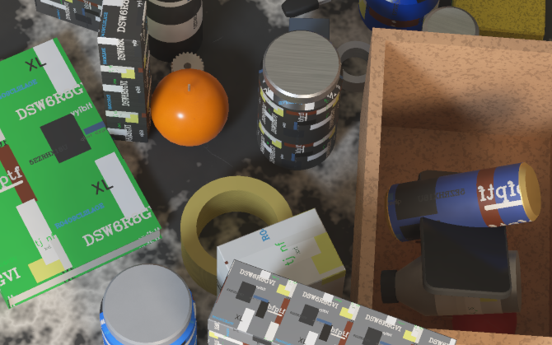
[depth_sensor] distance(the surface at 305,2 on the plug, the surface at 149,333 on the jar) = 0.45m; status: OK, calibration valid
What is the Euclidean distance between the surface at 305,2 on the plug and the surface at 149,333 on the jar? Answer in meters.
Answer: 0.45m.
